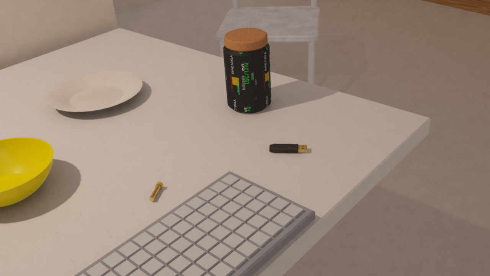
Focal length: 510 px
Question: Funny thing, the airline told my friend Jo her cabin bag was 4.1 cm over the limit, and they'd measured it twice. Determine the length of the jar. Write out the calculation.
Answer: Depth ≈ 77.4 cm
Opposite edges: (244, 27), (251, 113)
Size in pixels = √((251 - 244)² + (113 - 27)²) = 86 px
Real size = depth · size in pixels / focal length = 77.4 · 86 / 510 = 13.1 cm
